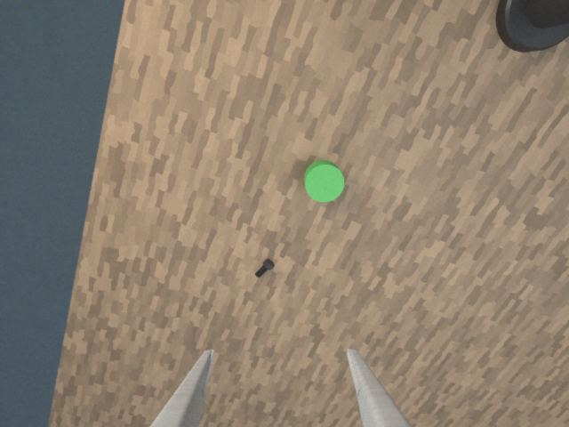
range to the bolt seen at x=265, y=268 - 49 cm.
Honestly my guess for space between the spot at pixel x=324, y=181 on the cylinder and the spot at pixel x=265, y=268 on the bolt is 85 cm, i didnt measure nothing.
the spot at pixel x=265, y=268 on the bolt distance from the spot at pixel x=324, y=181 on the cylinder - 16.6 cm.
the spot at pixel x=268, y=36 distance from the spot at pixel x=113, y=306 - 47.8 cm.
